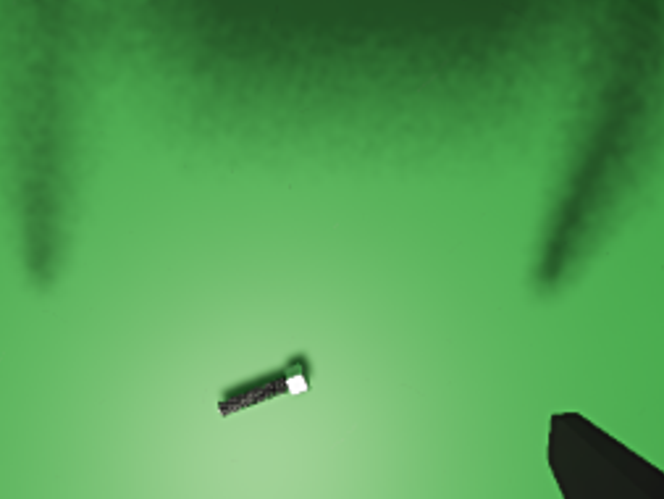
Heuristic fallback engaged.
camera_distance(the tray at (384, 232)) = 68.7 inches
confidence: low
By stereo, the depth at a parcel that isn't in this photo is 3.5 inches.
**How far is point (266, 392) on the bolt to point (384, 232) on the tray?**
About 1.8 inches

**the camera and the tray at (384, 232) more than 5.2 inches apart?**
Yes

